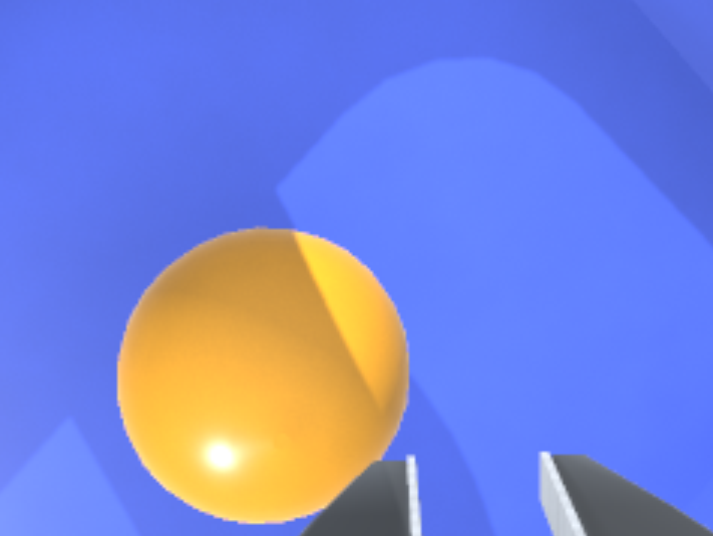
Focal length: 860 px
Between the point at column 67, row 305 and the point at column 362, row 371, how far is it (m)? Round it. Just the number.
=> 0.09
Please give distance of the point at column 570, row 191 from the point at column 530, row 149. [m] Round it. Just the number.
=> 0.02
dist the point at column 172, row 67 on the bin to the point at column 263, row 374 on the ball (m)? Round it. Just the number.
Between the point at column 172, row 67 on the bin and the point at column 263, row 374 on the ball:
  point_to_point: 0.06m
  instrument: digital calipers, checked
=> 0.06
